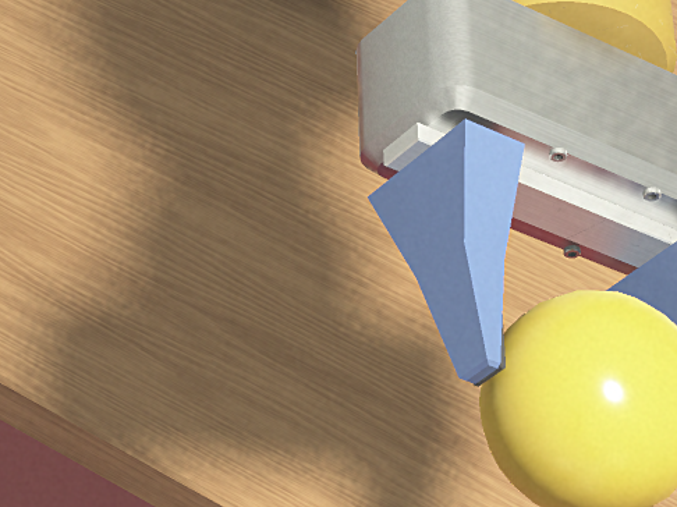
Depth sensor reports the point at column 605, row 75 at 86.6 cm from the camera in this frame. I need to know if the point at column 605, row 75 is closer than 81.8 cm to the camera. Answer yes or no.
no
